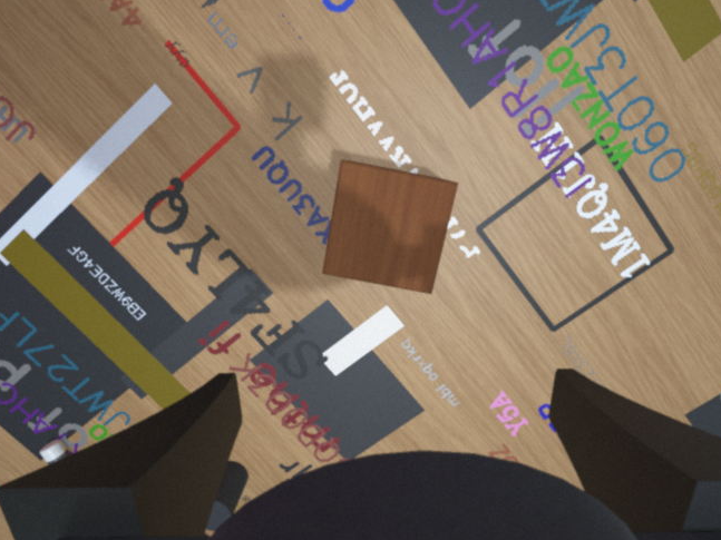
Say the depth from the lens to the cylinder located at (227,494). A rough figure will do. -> 27 cm
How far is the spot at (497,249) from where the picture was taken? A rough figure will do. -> 25 cm
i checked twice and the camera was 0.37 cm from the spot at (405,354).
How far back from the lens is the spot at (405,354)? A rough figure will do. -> I think there's been a mix-up: it looks like 27 cm, not 0.37 cm.
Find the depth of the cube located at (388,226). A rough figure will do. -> 19 cm
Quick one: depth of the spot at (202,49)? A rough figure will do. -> 23 cm
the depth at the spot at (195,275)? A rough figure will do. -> 27 cm
